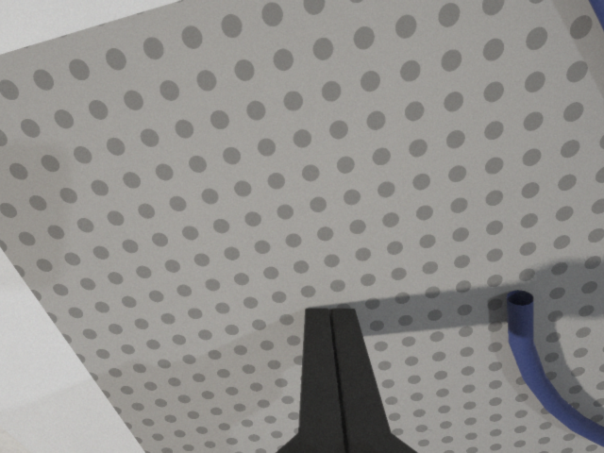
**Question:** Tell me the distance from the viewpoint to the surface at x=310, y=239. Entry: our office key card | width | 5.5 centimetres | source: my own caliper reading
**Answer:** Around 10.1 centimetres.

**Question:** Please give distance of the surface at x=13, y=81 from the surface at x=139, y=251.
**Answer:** Roughly 4.8 centimetres.

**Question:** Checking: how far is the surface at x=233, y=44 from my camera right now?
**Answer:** 7.9 centimetres.

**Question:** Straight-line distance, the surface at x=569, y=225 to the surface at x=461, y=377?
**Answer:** That's roughly 6 centimetres.

